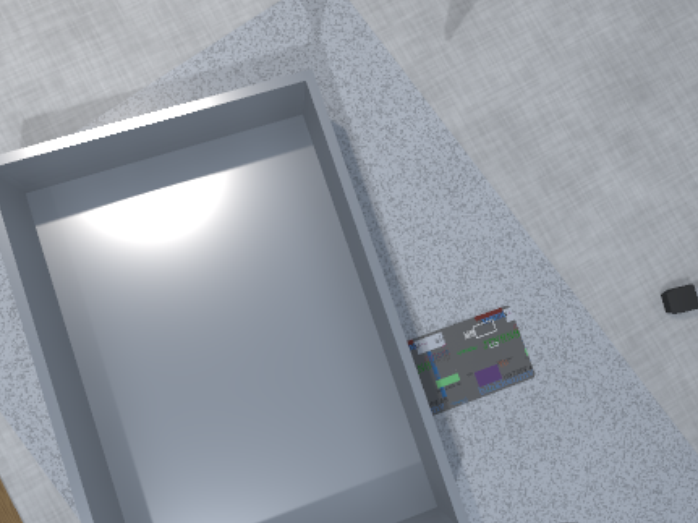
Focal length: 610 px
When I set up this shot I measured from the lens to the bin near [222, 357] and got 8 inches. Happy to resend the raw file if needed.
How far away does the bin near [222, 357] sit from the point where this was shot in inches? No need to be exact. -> 8 inches
